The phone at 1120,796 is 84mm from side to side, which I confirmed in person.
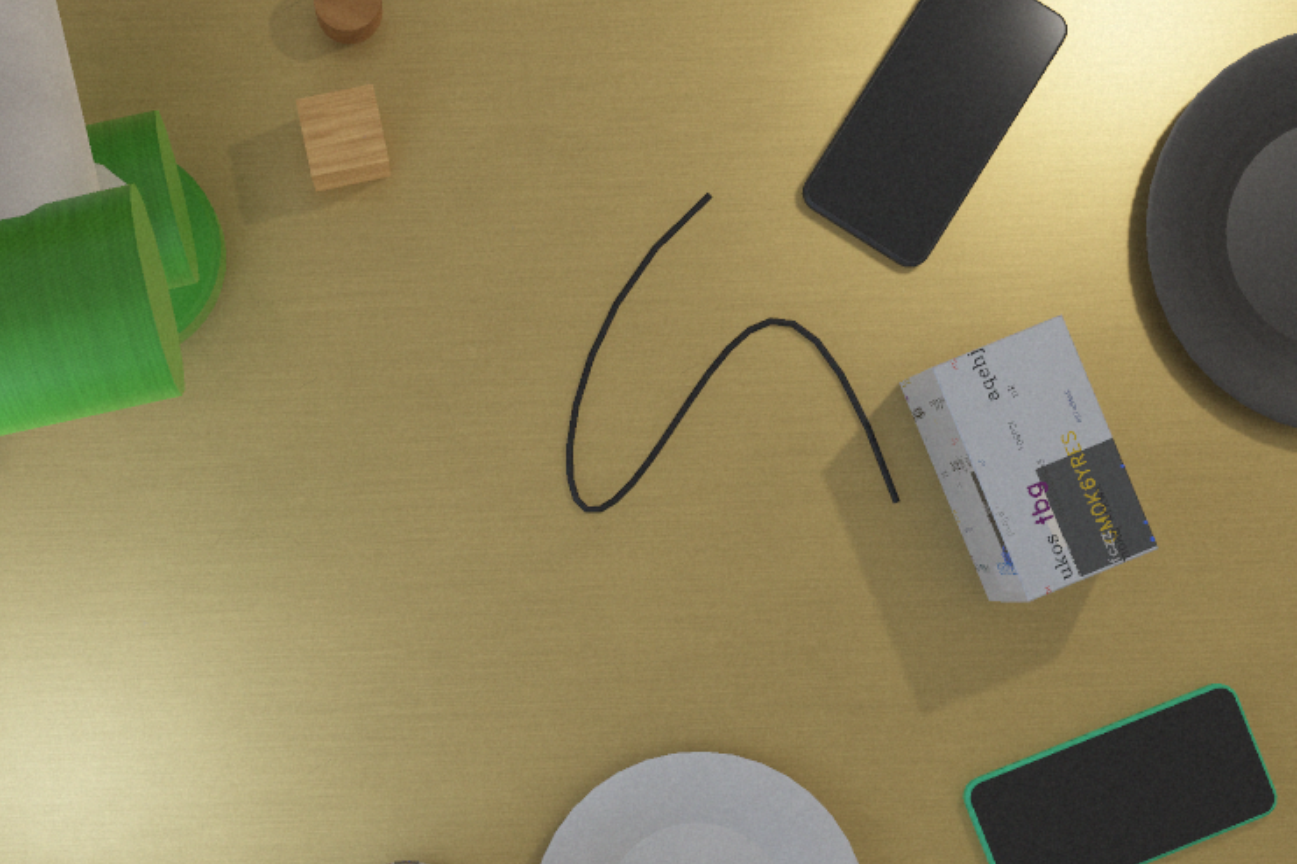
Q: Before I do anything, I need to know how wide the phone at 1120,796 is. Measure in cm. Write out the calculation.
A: Physical size = 8.4 cm (from the question)
Answer: 8.4 cm
